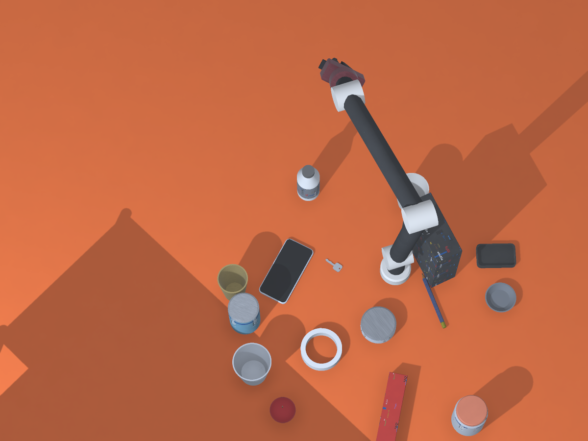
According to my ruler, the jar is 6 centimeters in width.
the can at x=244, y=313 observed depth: 297 centimeters
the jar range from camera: 290 centimeters
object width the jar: 6 centimeters
